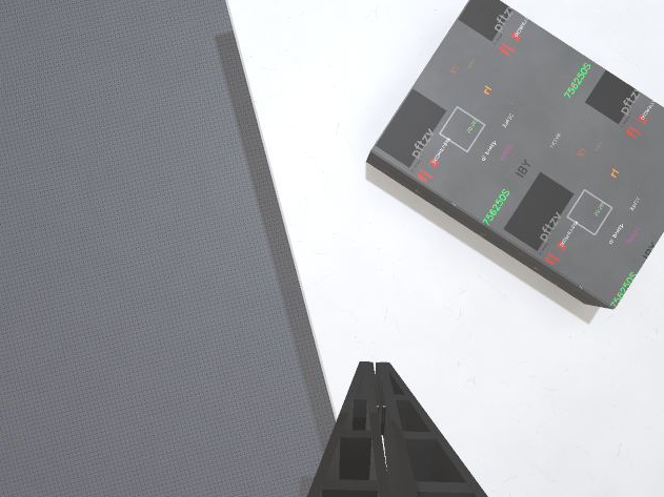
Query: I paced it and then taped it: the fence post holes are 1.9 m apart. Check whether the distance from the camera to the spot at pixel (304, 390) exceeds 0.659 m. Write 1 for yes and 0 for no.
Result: 1
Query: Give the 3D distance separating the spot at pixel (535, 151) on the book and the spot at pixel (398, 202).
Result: approximately 0.104 m
